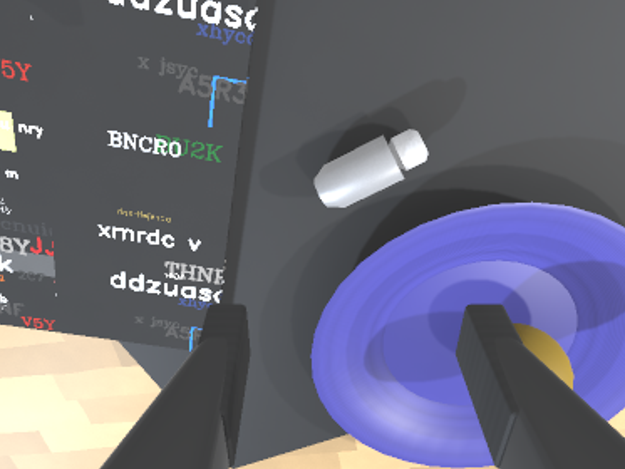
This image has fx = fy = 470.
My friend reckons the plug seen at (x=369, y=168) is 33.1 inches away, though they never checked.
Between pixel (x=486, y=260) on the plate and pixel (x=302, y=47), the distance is 5.6 inches.
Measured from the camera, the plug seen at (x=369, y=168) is 8 inches away.
